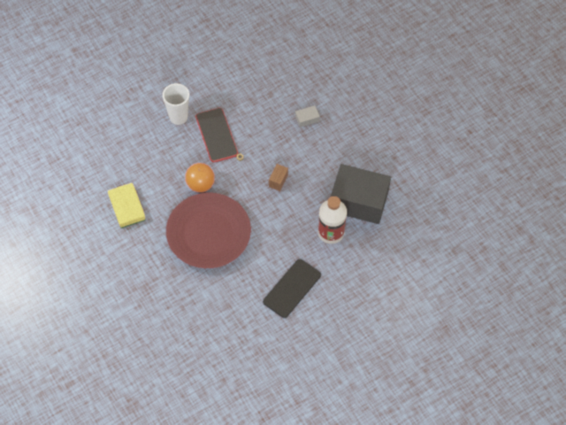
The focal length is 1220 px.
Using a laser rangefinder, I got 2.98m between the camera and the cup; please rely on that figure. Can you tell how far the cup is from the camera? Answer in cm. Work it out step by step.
Depth = 298.0 cm (given)
No estimate is needed, so the answer is 298.0 cm.
